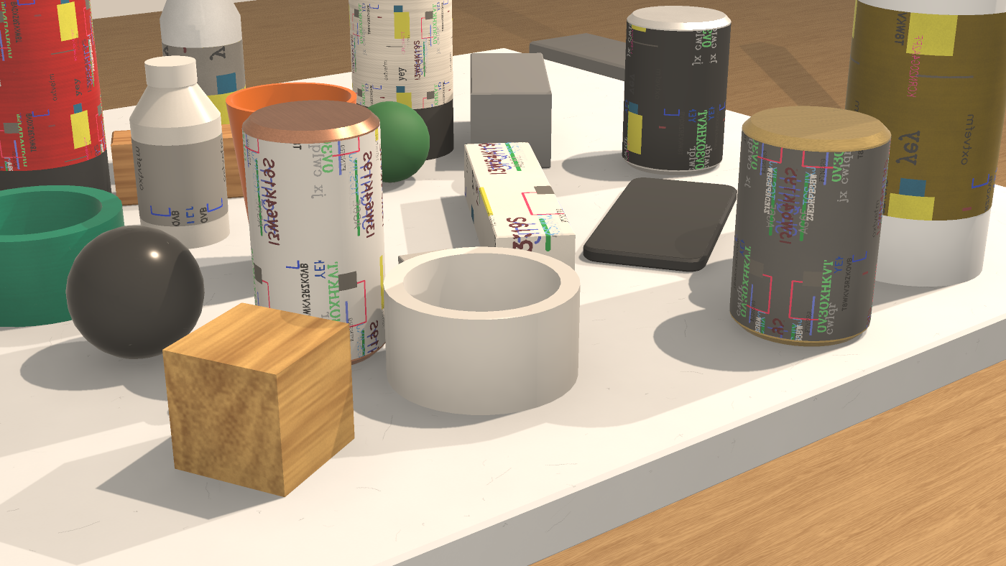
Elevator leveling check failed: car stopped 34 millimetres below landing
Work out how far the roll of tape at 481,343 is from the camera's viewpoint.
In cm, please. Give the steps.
Real span ≈ 9.1 cm
Opposite edges: (385, 331), (578, 331)
Span in pixels = 578 - 385 = 193 px
Focal length ≈ 1340 px
Depth = focal length · real span / span in pixels = 1340 · 9.1 / 193 = 63.2 cm
